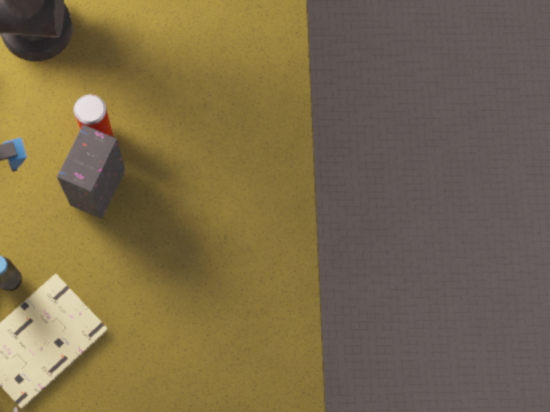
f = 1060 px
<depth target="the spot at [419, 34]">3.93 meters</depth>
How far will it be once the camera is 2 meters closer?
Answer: 1.93 meters
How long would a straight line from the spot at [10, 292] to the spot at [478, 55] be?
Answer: 2.16 meters
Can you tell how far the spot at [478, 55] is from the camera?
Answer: 3.92 meters
